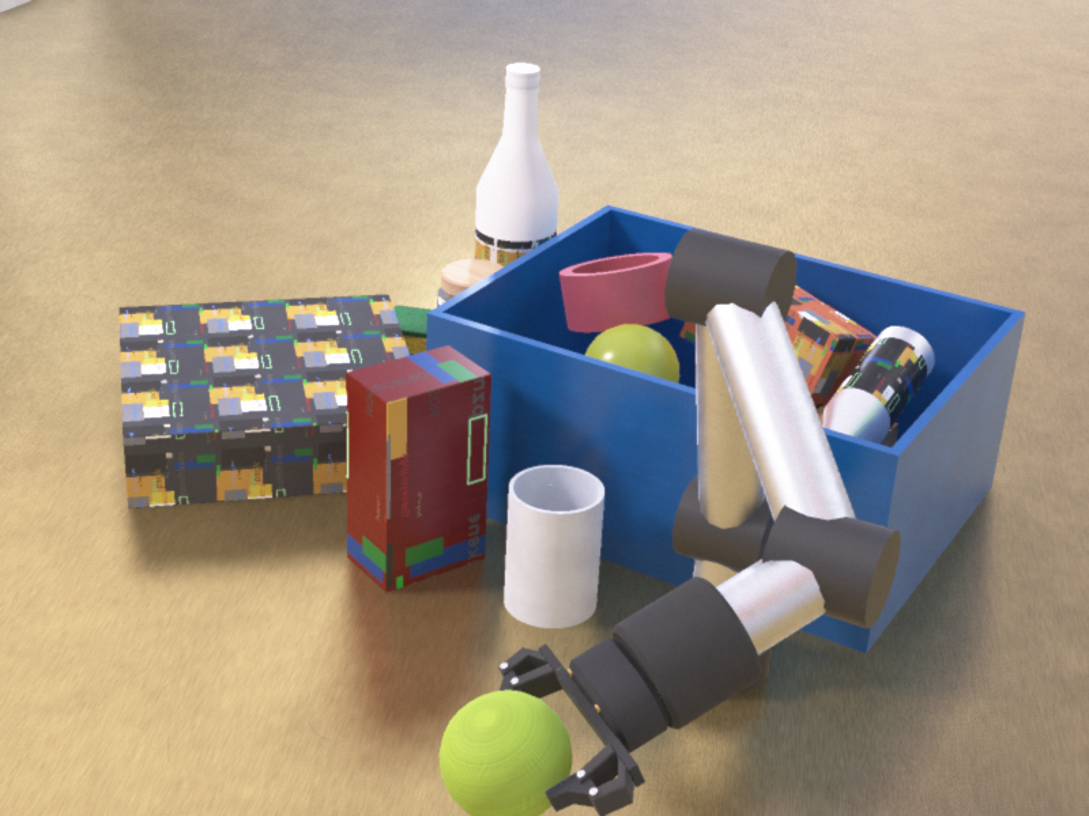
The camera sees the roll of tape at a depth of 1.44 m.
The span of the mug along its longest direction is 0.12 m.
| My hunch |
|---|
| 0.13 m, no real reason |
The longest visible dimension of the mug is 0.12 m.
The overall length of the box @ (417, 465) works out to 0.18 m.
